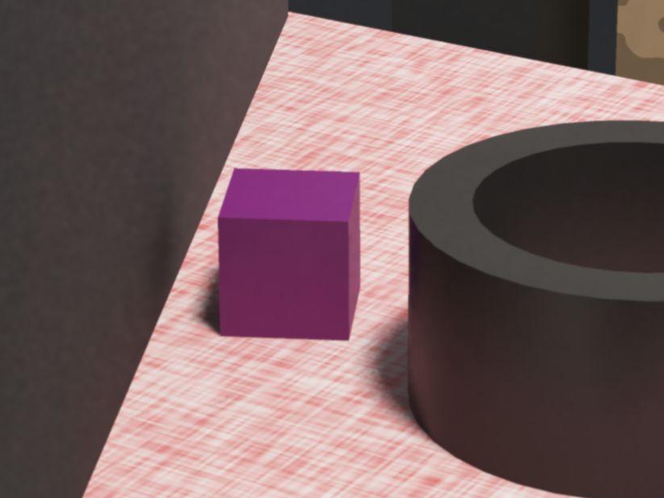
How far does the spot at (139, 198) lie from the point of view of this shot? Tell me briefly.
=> The depth of the spot at (139, 198) is 69.3 cm.
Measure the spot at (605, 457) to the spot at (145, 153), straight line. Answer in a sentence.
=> From the spot at (605, 457) to the spot at (145, 153) it is 13.8 cm.
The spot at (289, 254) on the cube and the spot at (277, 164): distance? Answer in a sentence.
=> The segment joining the spot at (289, 254) on the cube and the spot at (277, 164) has a length of 11.5 cm.
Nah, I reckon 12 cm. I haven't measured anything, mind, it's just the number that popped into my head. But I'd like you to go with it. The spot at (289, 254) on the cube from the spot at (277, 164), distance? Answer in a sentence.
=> The spot at (289, 254) on the cube and the spot at (277, 164) are 11.5 cm apart.
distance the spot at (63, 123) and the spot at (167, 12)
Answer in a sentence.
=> The Euclidean distance from the spot at (63, 123) to the spot at (167, 12) measures 11.8 cm.
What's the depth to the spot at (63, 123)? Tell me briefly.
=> The depth of the spot at (63, 123) is 60.6 cm.
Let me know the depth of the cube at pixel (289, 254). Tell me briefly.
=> The cube at pixel (289, 254) sits 70.7 cm from the camera.
